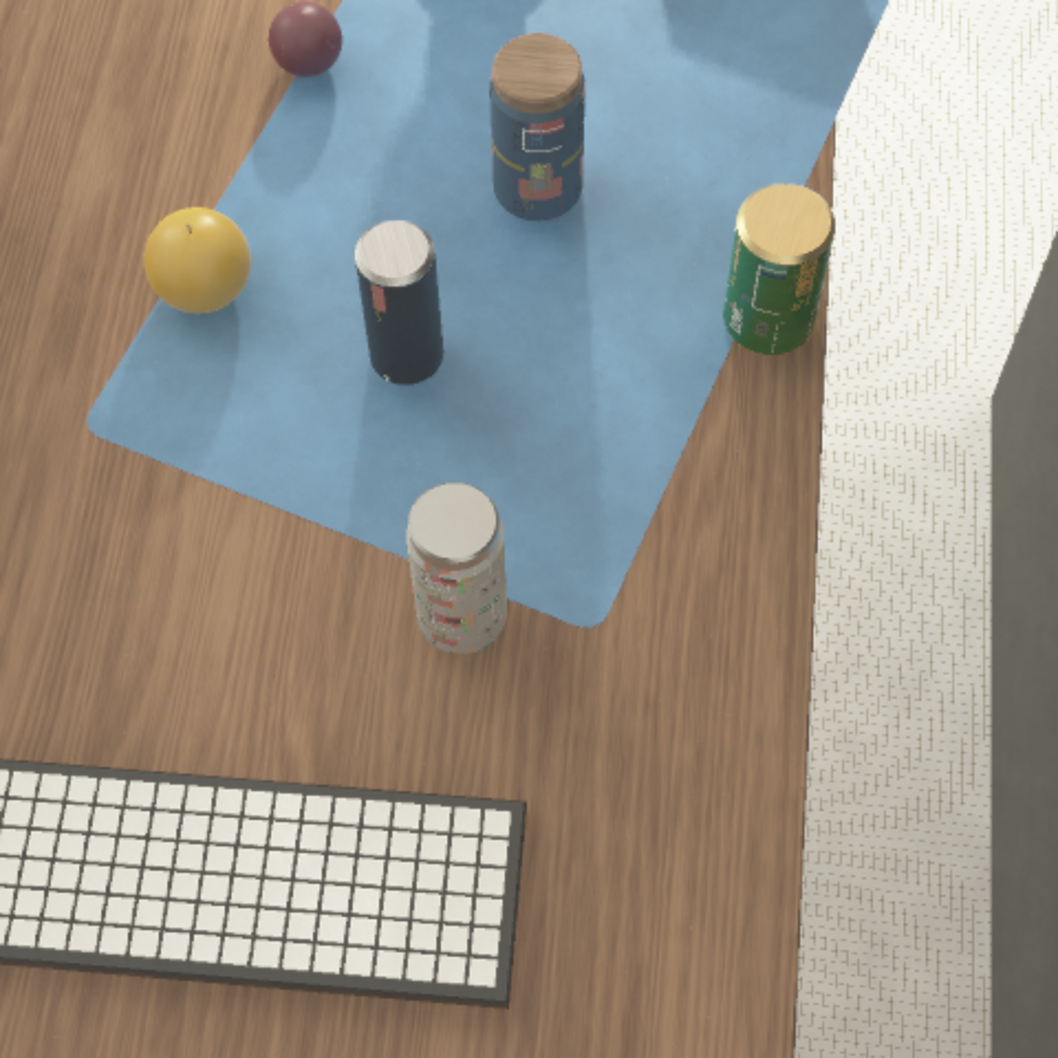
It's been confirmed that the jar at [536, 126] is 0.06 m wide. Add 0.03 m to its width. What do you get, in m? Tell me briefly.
Going by the figure you gave, it's 0.09 m.
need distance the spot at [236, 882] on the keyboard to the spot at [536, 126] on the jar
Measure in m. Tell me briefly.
I get 0.52 m.
